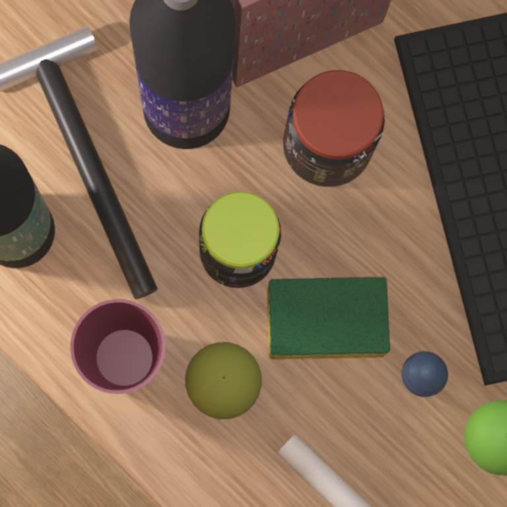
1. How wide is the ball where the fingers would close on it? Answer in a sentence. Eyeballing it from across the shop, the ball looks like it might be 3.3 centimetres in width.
I'd put it at 4.2 centimetres.
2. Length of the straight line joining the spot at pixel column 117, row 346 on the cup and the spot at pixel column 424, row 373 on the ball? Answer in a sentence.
My estimate is 29.3 centimetres.
